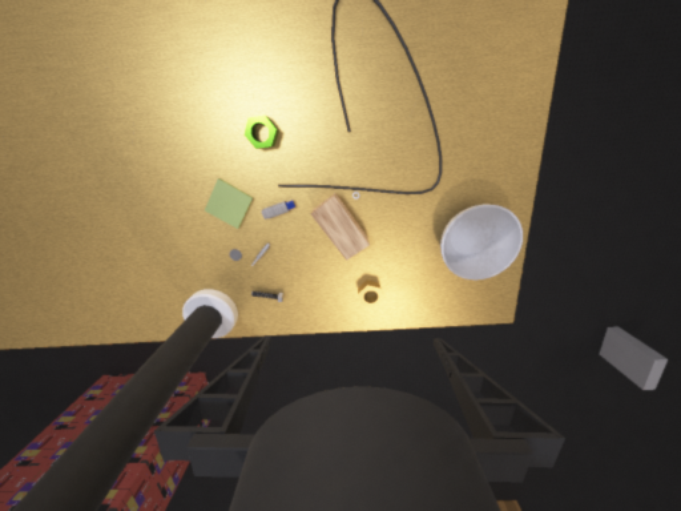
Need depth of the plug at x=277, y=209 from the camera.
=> about 41.4 cm
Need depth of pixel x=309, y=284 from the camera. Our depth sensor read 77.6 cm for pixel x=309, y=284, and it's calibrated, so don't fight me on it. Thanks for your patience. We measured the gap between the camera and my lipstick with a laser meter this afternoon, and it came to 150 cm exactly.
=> 77.6 cm
